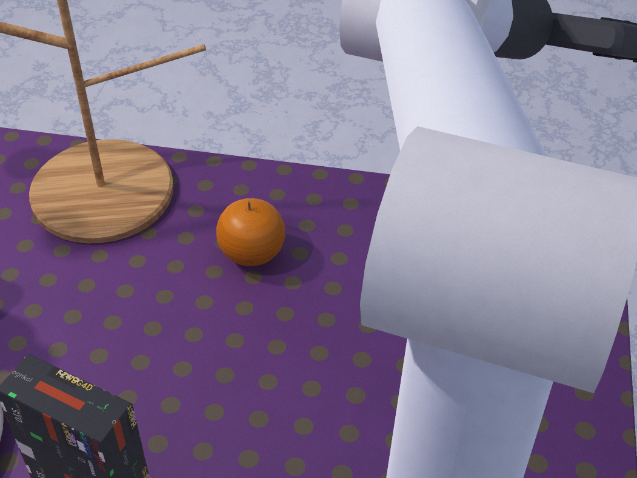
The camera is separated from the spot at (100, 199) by 1014 millimetres.
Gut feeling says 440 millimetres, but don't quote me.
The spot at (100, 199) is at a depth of 1014 millimetres.
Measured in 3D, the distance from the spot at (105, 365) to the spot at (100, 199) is 207 millimetres.
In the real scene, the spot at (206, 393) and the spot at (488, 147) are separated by 567 millimetres, point to point.
